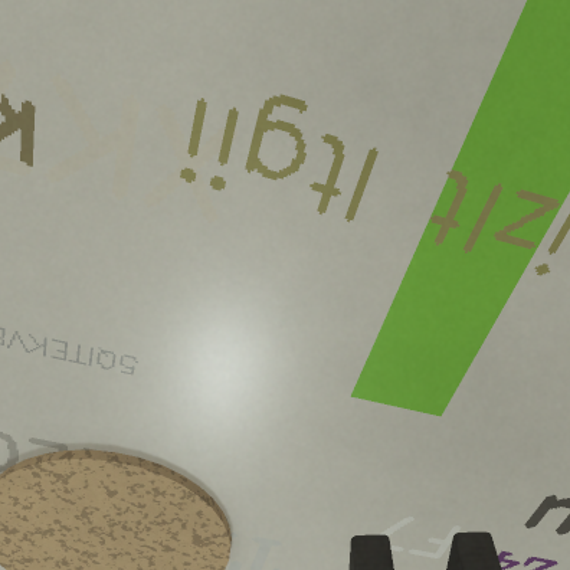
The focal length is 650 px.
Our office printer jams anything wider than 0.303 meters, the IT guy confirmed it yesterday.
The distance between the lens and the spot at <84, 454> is 0.22 meters.
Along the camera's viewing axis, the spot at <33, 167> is 0.165 meters out.
